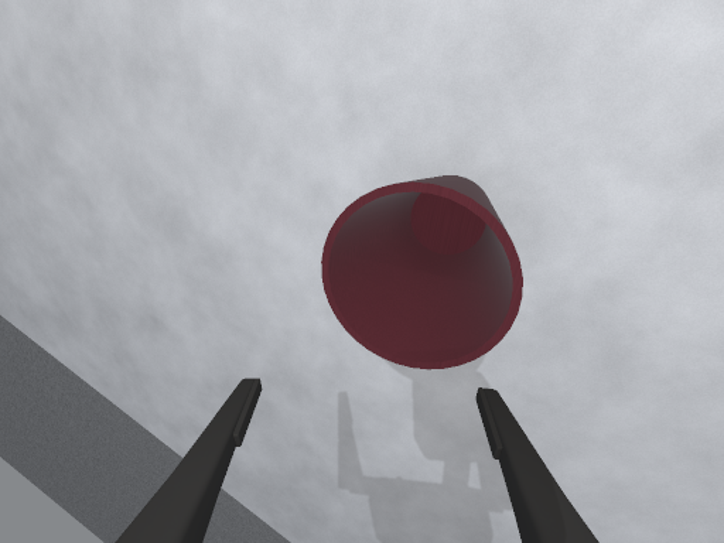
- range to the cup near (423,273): 18.9 cm.
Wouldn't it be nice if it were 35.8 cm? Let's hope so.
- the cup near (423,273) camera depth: 18.9 cm.
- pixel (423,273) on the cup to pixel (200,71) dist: 19.1 cm.
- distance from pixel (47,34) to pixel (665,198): 40.6 cm.
